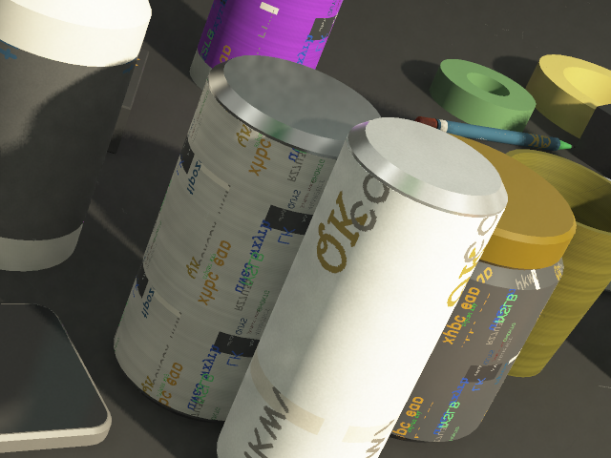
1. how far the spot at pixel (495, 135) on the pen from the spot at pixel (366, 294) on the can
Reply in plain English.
Roughly 0.449 meters.
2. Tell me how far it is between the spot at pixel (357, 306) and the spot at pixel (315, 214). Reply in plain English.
Looks like 0.034 meters.
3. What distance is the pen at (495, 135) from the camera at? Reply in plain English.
Depth: 0.801 meters.
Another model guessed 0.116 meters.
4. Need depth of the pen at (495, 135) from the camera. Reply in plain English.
Maybe 0.801 meters.
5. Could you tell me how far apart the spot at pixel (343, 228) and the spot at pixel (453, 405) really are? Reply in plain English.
They're about 0.133 meters apart.
